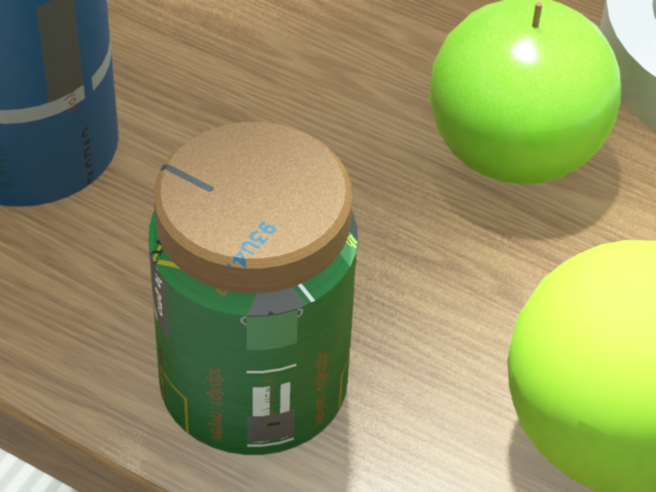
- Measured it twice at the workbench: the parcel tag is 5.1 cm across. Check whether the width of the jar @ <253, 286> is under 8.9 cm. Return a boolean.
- true
